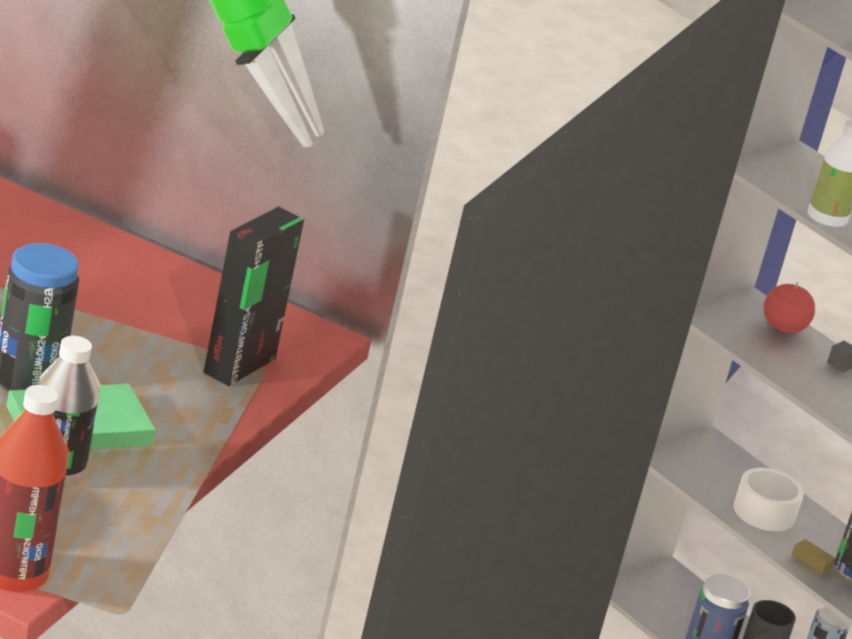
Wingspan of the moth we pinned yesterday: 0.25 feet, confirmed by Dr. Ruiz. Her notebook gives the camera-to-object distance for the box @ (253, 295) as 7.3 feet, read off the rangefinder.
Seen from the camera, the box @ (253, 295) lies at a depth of 7.3 feet.
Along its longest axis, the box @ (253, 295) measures 0.5 feet.
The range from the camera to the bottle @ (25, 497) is 6.4 feet.
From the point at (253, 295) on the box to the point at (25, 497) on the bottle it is 1.2 feet.
